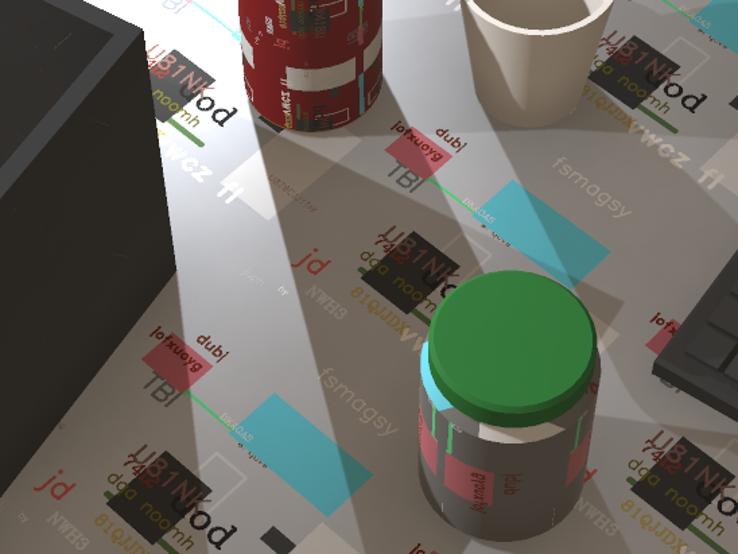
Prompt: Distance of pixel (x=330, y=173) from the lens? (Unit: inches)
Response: 41.4 inches

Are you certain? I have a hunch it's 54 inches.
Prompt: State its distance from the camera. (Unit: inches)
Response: 41.4 inches

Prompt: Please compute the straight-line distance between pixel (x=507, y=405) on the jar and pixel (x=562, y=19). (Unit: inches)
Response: 10.9 inches

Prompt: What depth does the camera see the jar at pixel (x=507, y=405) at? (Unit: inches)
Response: 33.7 inches

